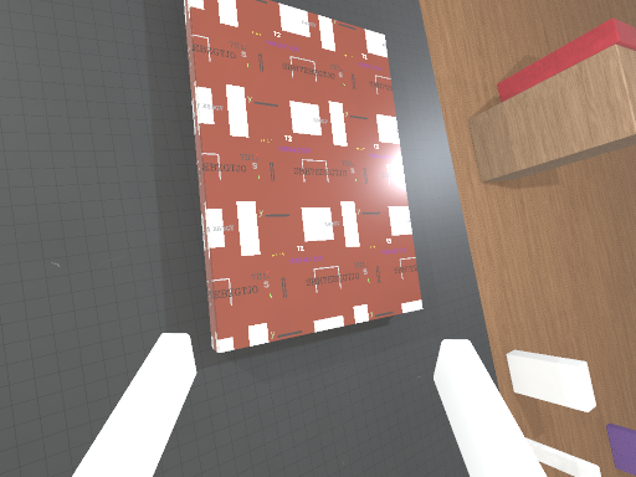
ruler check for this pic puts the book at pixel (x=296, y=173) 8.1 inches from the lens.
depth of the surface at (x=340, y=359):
8.7 inches
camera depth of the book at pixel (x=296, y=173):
8.1 inches
